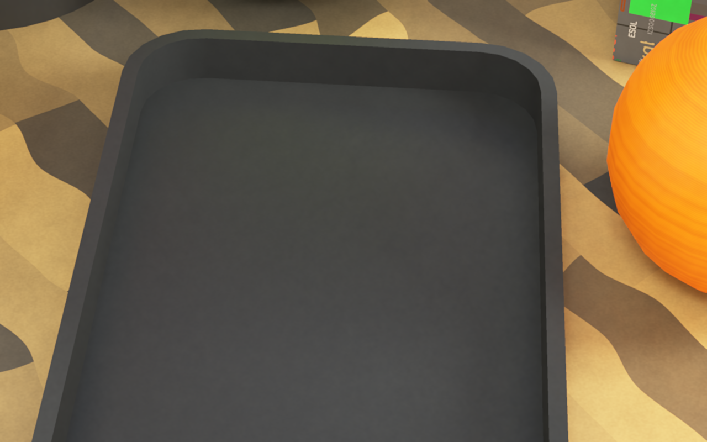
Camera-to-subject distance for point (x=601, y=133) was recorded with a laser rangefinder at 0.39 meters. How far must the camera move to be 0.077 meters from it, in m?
0.313 meters

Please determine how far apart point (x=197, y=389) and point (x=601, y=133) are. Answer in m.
0.106 meters

